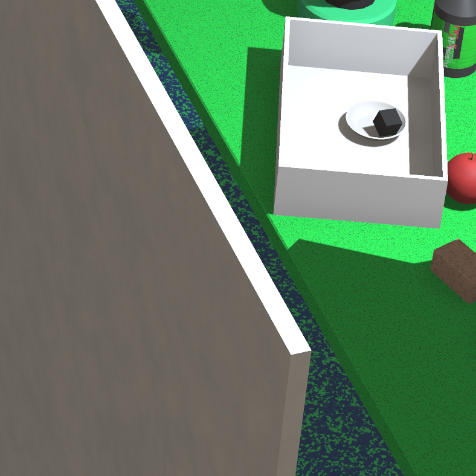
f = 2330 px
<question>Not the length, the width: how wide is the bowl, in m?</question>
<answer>0.08 metres</answer>
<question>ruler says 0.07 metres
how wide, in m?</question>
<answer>0.07 metres</answer>
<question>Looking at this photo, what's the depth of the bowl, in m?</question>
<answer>2.71 metres</answer>
